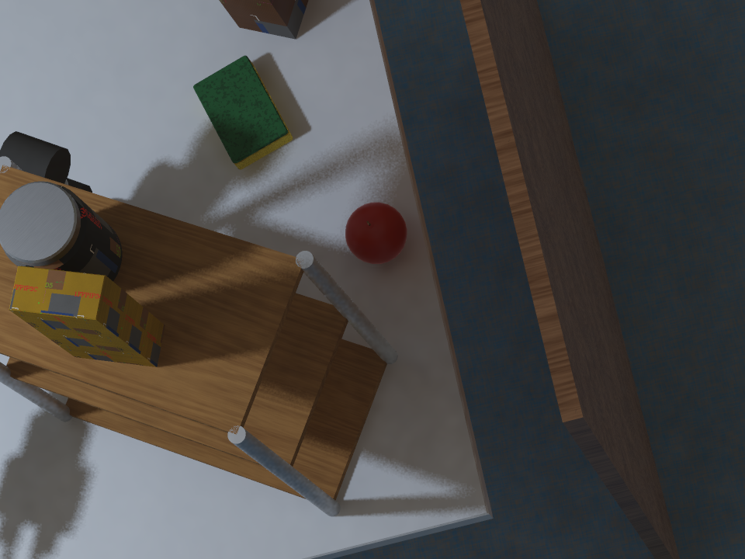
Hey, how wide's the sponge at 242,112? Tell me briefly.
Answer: The sponge at 242,112: about 0.08 m.
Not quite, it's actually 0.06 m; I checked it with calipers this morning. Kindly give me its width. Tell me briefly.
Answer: 0.06 m wide.
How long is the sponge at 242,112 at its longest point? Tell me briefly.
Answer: 0.09 m end to end.
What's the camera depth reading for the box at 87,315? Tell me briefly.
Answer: The camera is 1.71 m from the box at 87,315.
